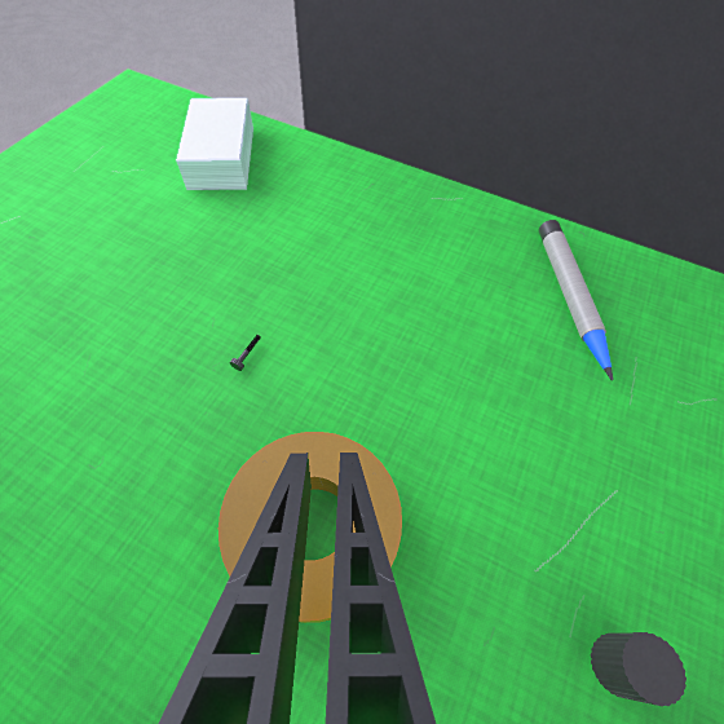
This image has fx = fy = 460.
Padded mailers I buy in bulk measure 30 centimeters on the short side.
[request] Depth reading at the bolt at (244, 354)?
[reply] 23.5 centimeters
